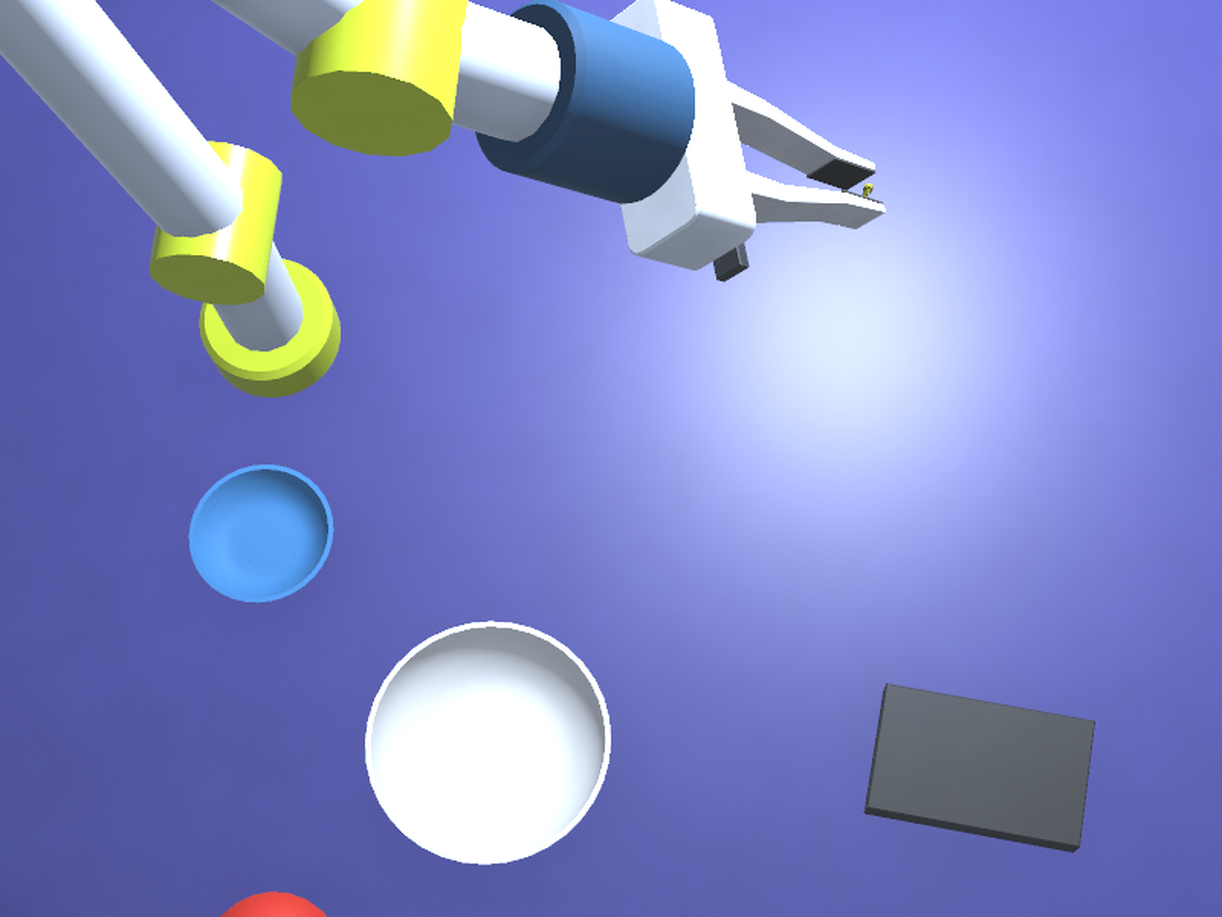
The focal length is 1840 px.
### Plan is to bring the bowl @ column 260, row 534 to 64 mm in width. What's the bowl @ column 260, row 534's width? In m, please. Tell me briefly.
Looks like 0.083 metres.

